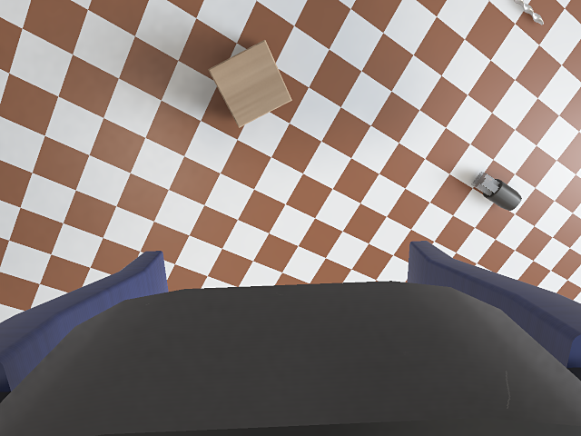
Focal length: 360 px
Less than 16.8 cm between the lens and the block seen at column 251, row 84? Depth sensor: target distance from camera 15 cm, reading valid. yes
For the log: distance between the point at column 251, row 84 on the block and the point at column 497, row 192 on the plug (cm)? 15.8 cm
